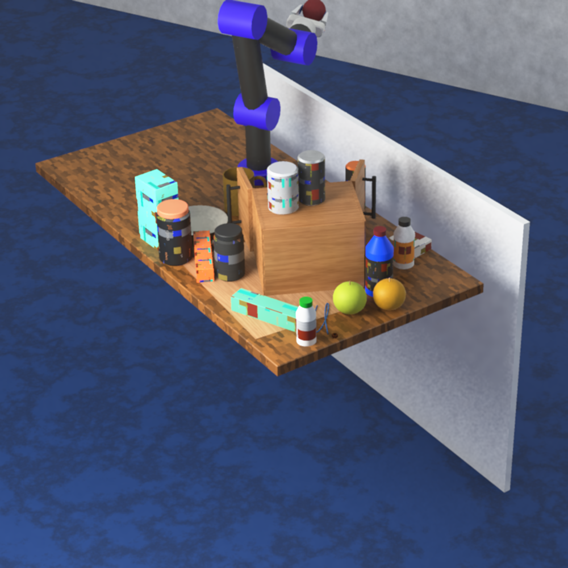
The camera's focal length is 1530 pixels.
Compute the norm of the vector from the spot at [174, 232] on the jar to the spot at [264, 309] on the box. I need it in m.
roughly 0.35 m

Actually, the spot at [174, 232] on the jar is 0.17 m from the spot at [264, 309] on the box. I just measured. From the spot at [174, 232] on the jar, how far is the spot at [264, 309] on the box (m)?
0.17 m

